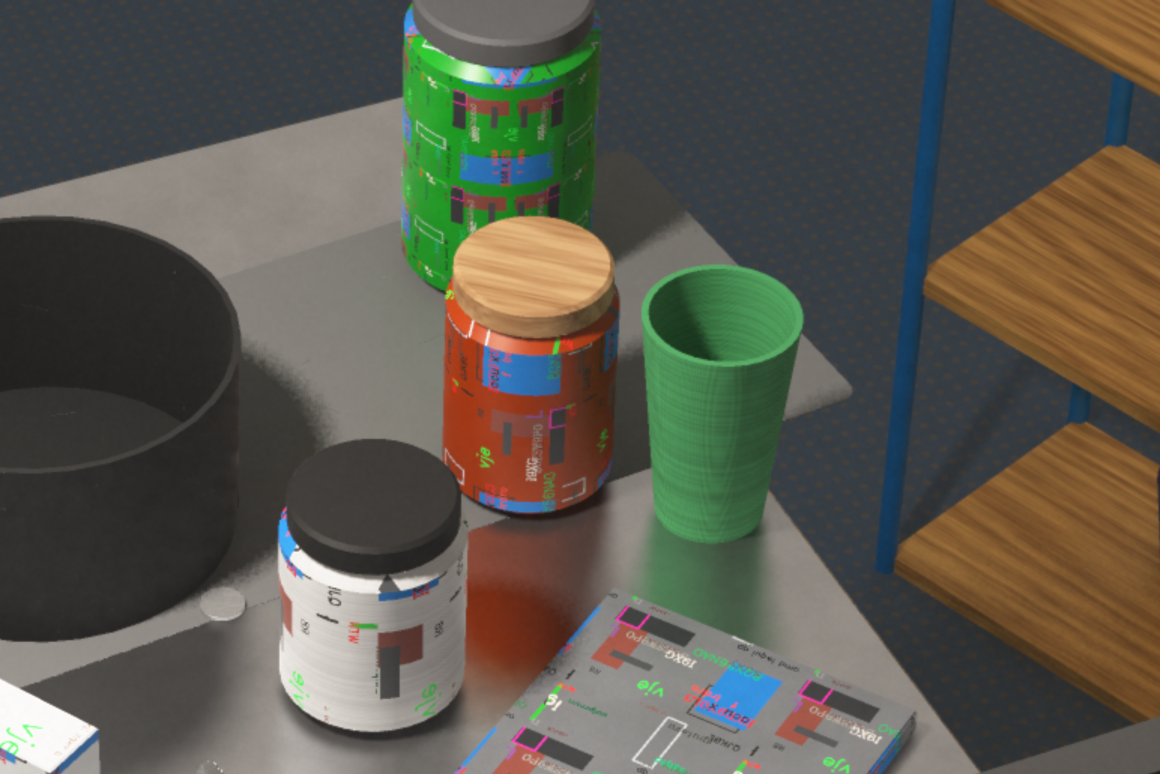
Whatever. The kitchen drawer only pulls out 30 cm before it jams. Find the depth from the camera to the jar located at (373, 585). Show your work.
Actual span: about 7.5 cm
Edges: (280, 585), (466, 585)
Span in the image = 466 - 280 = 186 px
Focal length: about 4810 px
Distance = focal length * actual span / span in the image = 4810 * 7.5 / 186 = 194.0 cm
